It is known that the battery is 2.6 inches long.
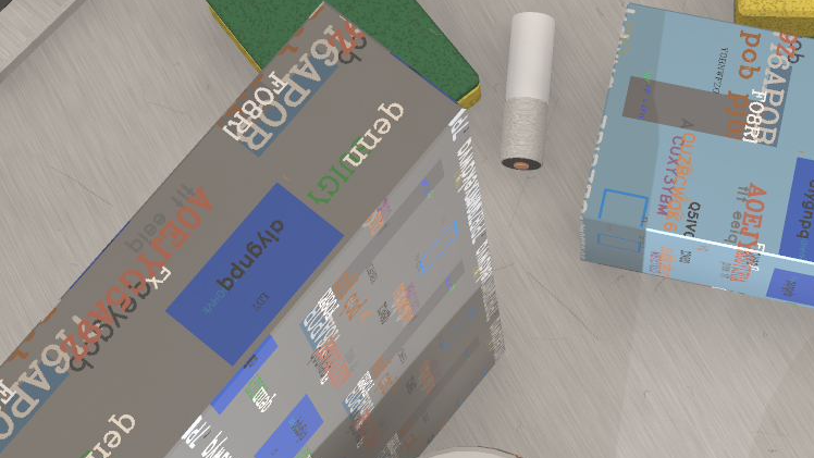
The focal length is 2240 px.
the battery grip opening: 0.7 inches
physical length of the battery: 2.6 inches
